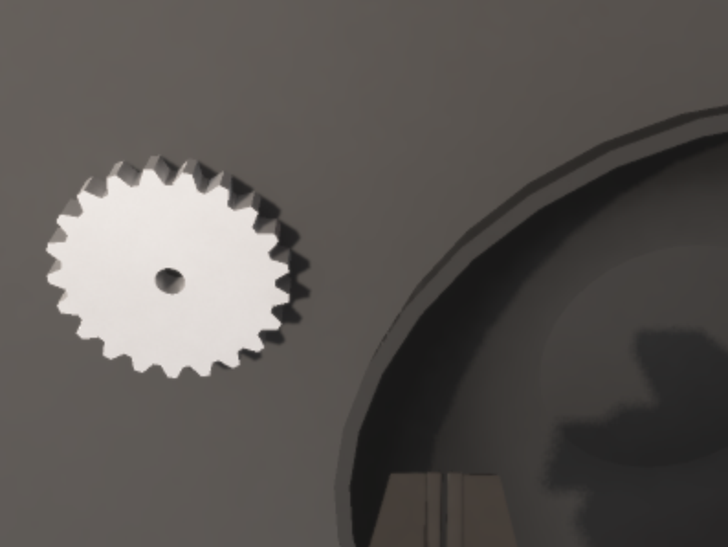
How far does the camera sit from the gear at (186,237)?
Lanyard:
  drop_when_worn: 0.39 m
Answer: 0.196 m
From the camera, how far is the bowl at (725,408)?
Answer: 0.224 m
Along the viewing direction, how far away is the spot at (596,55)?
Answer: 0.185 m
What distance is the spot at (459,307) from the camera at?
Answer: 0.193 m
